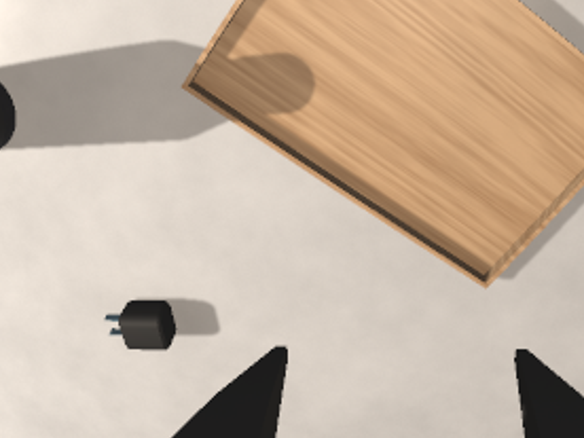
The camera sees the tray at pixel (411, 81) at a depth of 368 mm.
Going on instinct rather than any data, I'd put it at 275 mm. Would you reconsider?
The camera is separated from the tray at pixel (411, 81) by 368 mm.
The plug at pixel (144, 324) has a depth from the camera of 448 mm.
